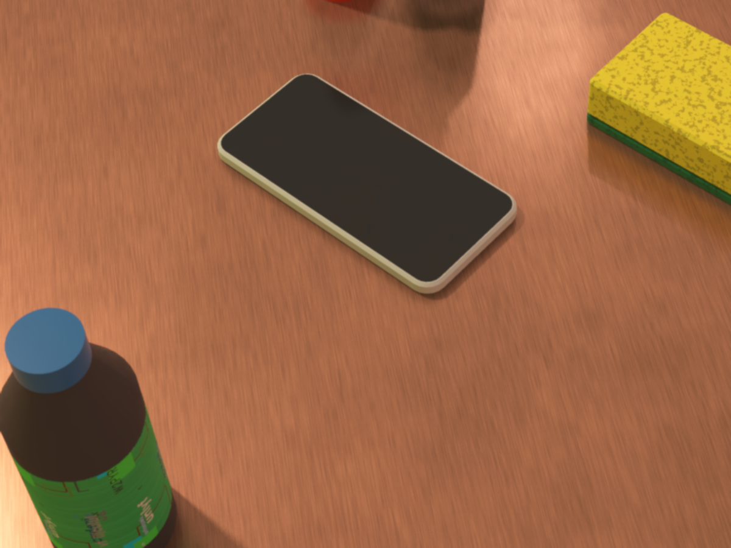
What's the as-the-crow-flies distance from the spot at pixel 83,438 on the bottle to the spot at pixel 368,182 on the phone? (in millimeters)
That's roughly 249 mm.
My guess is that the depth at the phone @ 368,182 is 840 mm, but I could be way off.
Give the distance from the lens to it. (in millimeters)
Depth: 787 mm.
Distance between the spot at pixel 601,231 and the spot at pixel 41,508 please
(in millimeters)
Straight line: 306 mm.
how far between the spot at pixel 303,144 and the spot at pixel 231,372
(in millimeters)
Straight line: 138 mm.
